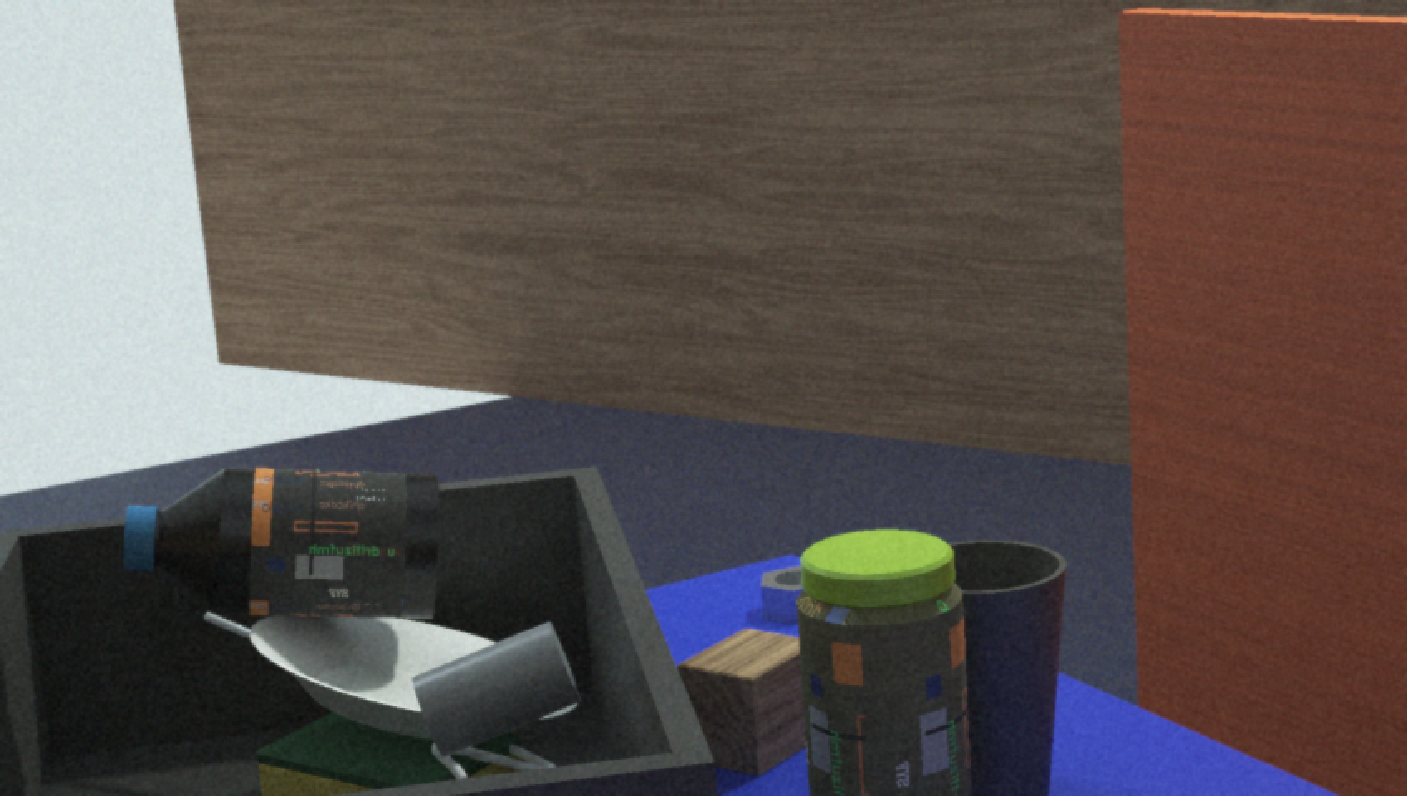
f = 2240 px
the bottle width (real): 66 mm.
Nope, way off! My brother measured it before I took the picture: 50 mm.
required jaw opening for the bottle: 50 mm.
